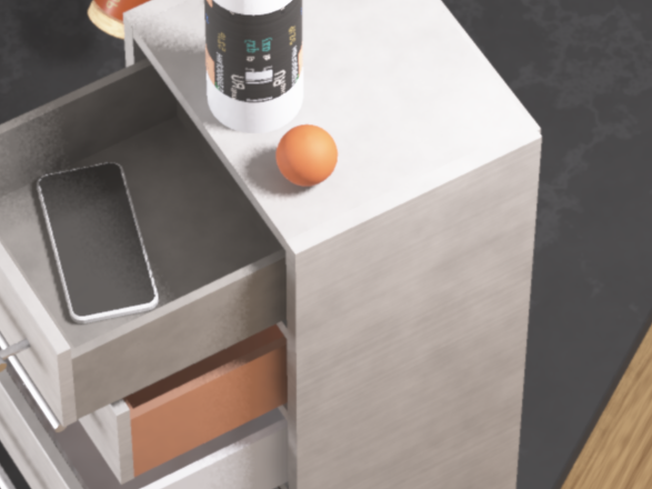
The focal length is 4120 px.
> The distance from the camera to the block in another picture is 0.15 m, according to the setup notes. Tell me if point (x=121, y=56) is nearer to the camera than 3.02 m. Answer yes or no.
no
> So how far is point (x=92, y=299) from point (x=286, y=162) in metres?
About 0.21 m.
